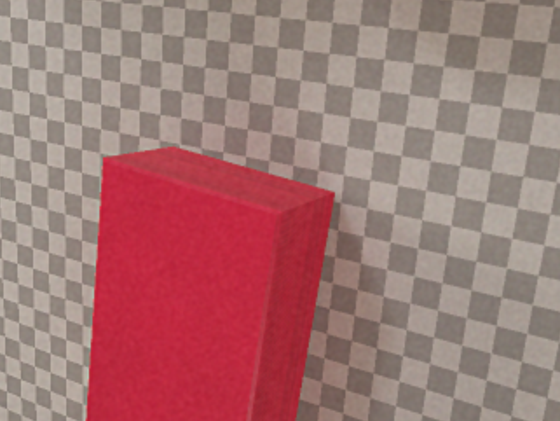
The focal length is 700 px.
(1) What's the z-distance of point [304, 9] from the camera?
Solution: 20.1 centimetres.
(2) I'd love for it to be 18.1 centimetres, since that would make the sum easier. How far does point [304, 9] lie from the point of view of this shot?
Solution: 20.1 centimetres.
